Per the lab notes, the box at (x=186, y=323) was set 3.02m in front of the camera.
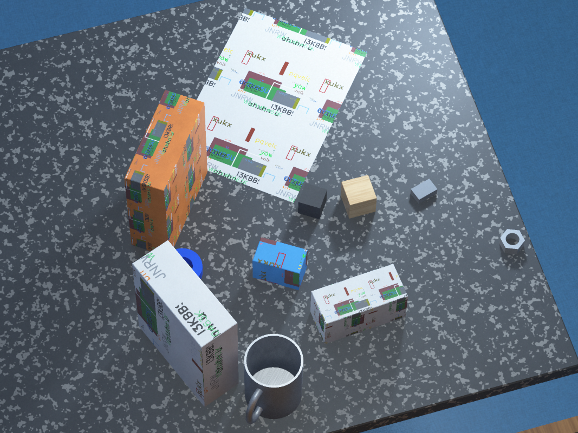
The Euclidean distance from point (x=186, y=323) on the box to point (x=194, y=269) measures 0.25m.
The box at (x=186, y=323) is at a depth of 3.02m.
